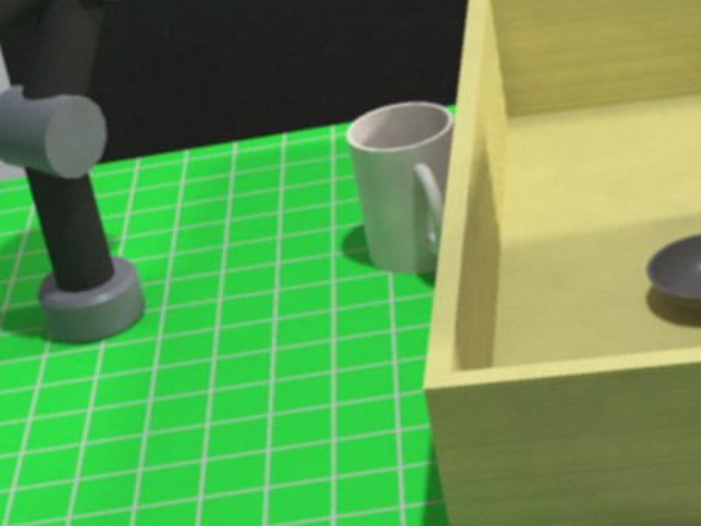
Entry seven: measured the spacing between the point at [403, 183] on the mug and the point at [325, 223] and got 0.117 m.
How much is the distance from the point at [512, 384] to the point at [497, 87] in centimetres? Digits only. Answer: 43.4
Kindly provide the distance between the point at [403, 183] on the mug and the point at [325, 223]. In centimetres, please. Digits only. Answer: 11.7
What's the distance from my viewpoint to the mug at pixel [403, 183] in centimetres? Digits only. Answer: 117.8
